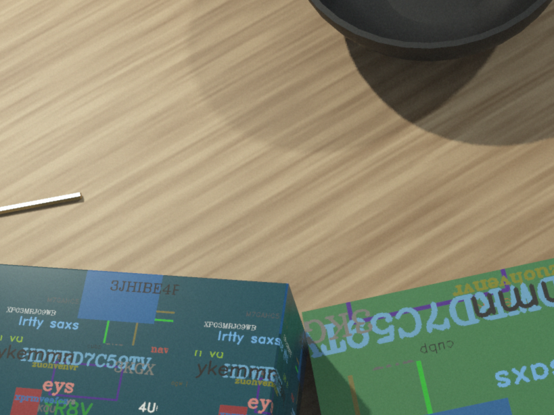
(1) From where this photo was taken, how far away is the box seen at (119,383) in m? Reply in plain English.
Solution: It's about 0.55 m away.
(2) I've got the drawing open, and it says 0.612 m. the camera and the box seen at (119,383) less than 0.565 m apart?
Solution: Nope.
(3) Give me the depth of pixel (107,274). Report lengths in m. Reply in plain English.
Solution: 0.637 m from the camera.
